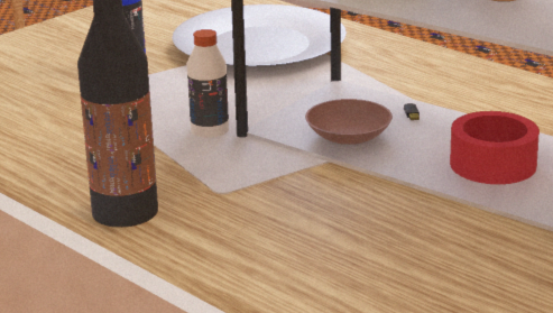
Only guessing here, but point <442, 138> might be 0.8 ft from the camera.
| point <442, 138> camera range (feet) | 5 |
